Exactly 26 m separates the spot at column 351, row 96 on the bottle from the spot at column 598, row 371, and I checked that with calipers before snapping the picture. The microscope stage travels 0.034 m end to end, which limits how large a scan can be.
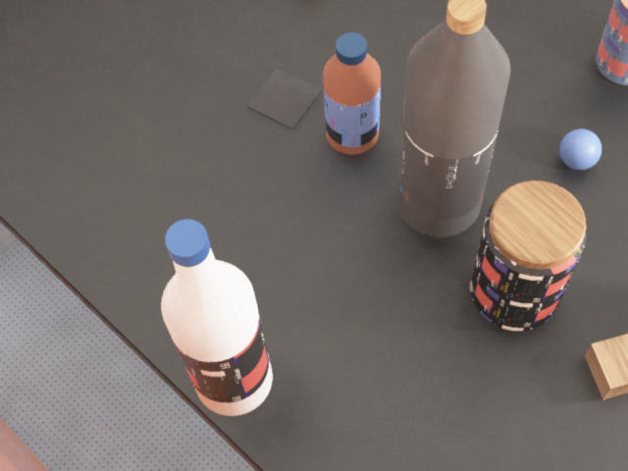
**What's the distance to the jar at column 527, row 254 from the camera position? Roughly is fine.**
0.86 m.

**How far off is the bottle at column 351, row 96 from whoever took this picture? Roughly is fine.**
1 m.

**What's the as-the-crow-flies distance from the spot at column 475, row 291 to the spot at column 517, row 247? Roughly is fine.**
0.13 m.

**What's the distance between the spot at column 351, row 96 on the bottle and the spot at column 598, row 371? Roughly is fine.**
26 m can't be right. It looks like about 0.36 m.

